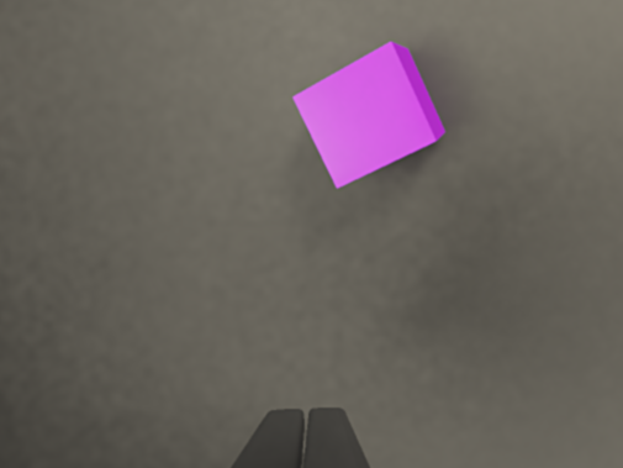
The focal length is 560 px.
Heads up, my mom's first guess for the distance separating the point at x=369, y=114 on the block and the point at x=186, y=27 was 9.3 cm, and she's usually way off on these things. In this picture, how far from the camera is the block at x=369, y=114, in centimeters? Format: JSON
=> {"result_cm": 9.4}
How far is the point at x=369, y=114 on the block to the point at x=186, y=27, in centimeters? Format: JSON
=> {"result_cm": 5}
